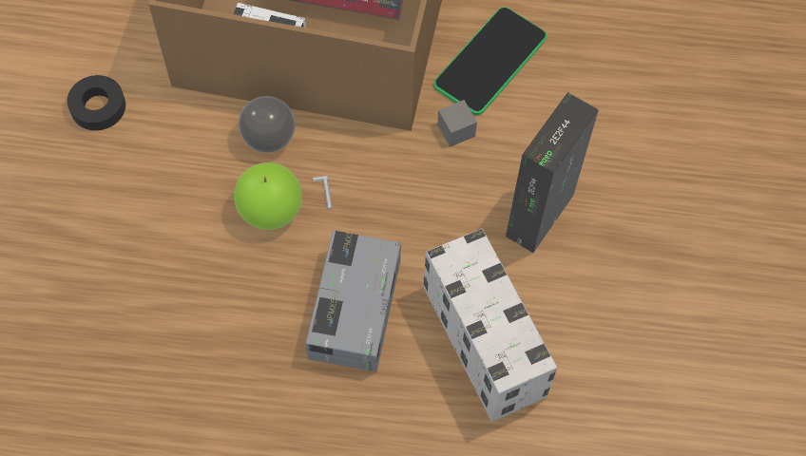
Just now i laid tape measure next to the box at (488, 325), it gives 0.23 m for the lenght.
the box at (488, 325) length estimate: 0.23 m
